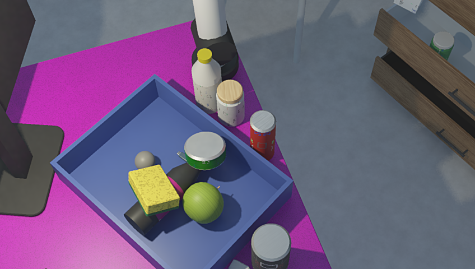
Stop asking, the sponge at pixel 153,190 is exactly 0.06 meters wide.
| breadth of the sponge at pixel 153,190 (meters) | 0.06 |
